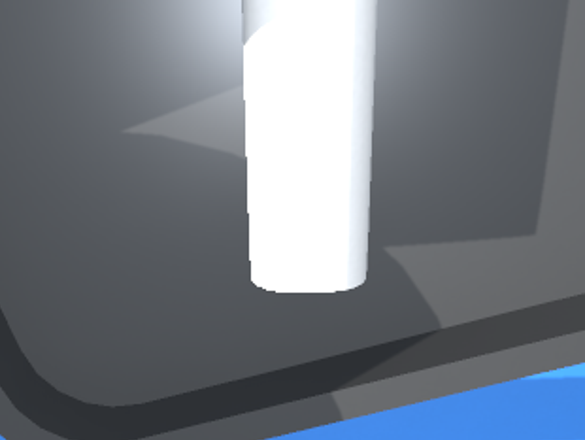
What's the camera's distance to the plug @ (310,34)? 6.6 cm
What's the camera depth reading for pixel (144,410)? 9.2 cm
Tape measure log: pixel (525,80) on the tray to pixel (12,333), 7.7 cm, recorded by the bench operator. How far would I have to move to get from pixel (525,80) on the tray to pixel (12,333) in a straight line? 7.7 cm
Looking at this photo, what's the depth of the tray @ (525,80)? 8.2 cm
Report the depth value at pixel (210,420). 8.7 cm
